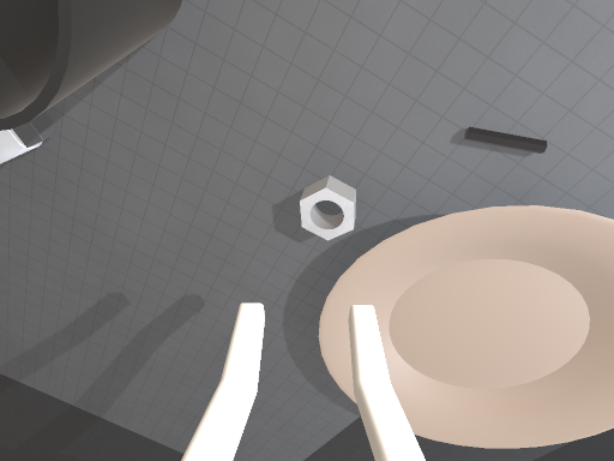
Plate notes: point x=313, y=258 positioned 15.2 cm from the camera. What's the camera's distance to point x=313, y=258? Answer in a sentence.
The scene depth at point x=313, y=258 is 15.2 cm.
